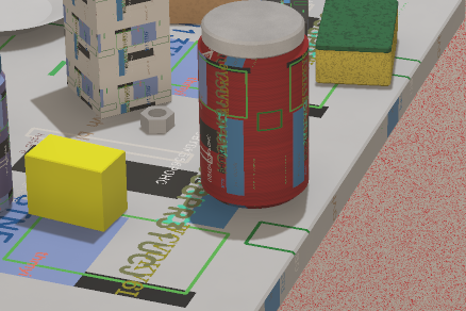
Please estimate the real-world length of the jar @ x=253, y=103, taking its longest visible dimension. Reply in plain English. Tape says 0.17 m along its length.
The overall length of the jar @ x=253, y=103 works out to 0.17 m.

